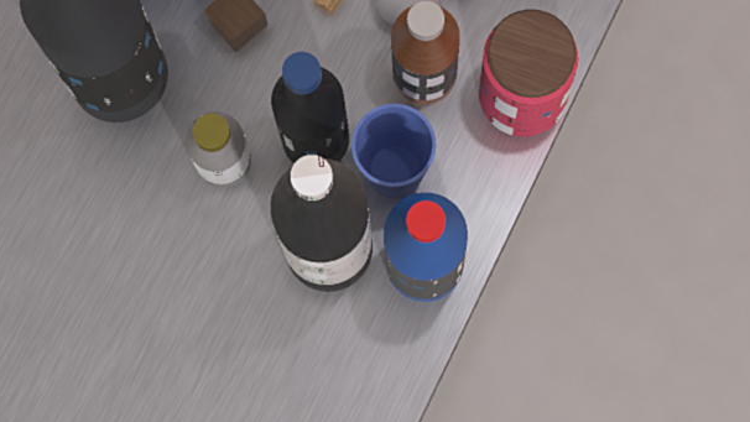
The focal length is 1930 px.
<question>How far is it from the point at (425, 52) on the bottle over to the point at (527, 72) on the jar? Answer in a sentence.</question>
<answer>The straight-line distance between the point at (425, 52) on the bottle and the point at (527, 72) on the jar is 0.09 m.</answer>
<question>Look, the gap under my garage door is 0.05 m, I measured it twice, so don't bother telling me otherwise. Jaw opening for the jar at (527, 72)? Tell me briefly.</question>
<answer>Width-wise, the jar at (527, 72) comes in at 0.08 m.</answer>
